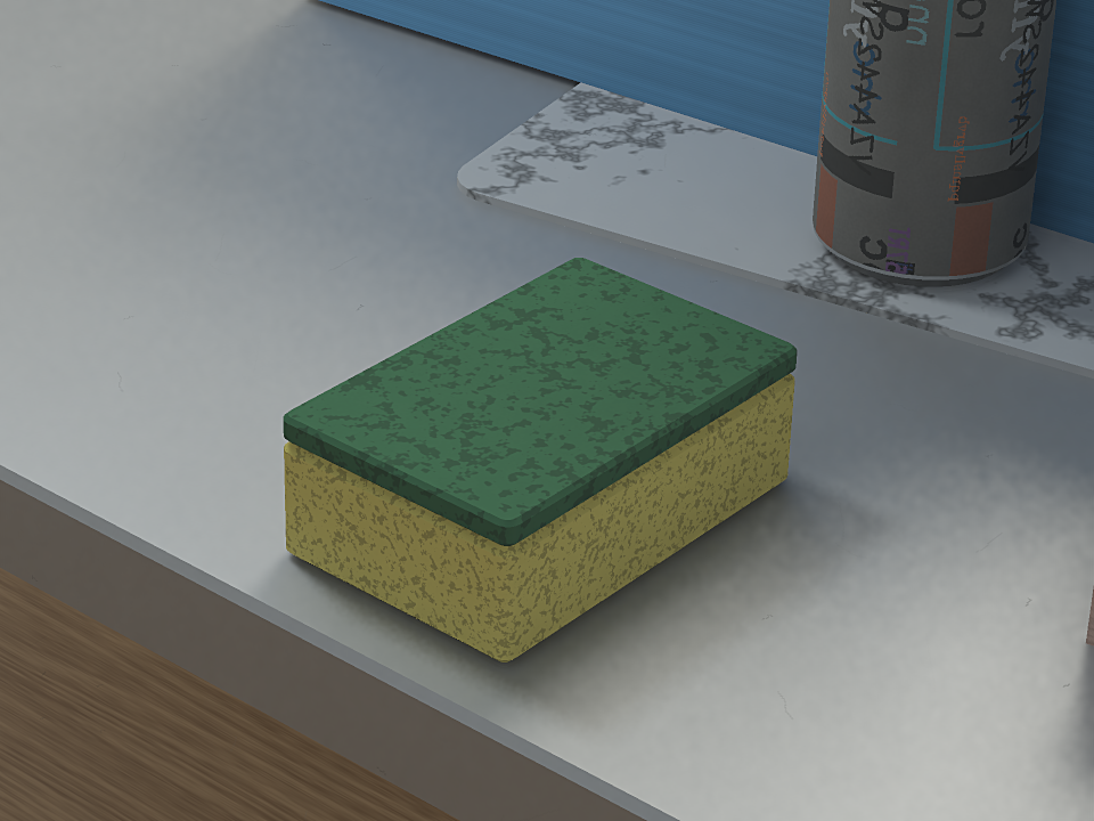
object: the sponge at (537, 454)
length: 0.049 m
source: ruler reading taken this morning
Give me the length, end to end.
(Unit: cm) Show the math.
Physical size ≈ 4.9 cm, as given
Answer: 4.9 cm
